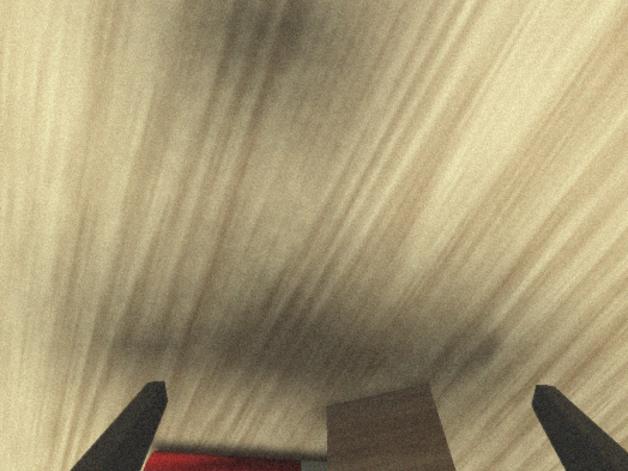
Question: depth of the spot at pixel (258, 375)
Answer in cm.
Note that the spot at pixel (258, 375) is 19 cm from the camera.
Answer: 19 cm

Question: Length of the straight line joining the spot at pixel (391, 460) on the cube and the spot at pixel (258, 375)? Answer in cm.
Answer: ~6.9 cm

